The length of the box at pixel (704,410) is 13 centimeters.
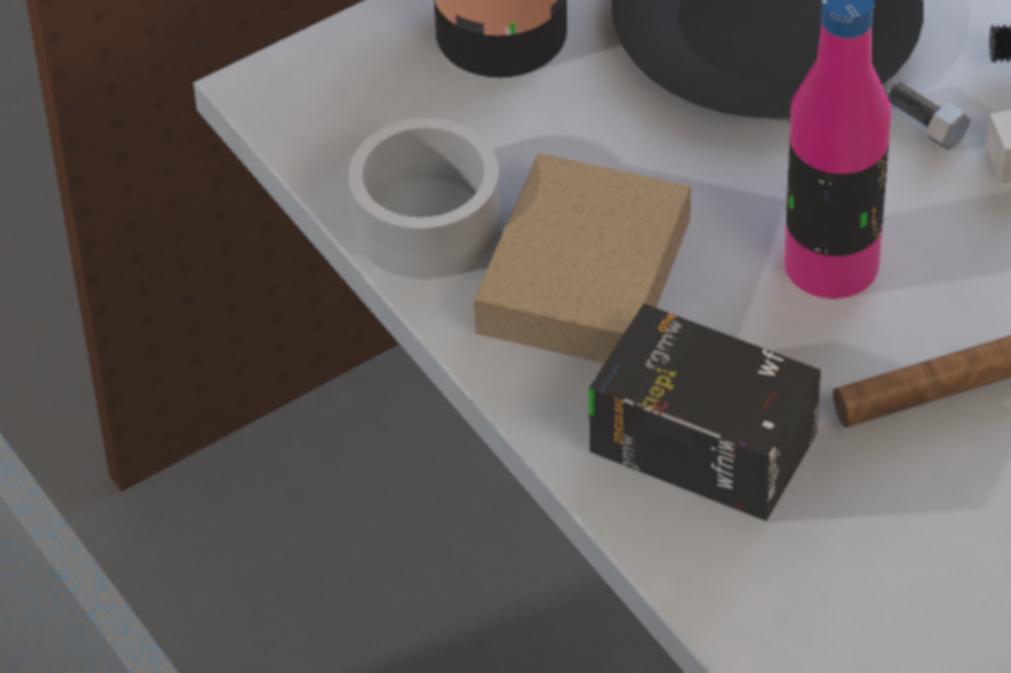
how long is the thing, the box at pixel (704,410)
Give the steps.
Real span ≈ 13.0 cm, as given
There's nothing to calculate: the length is 13.0 cm.
